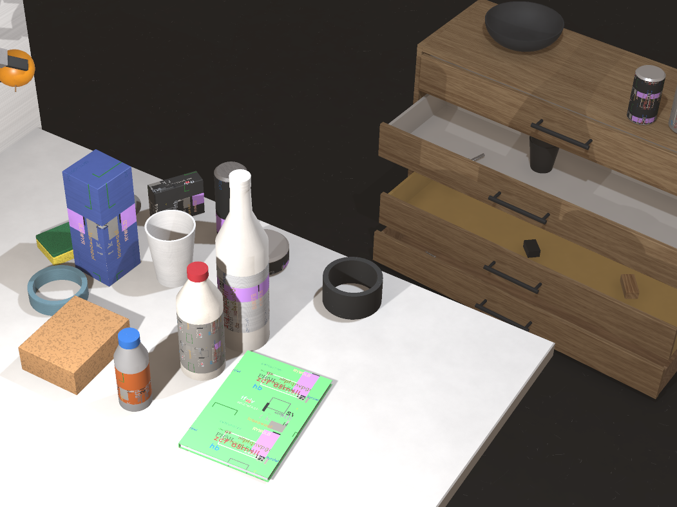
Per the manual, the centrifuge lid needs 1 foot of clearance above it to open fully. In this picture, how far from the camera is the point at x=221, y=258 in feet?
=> 6.1
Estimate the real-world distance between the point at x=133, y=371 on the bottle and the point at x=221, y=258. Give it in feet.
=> 0.7
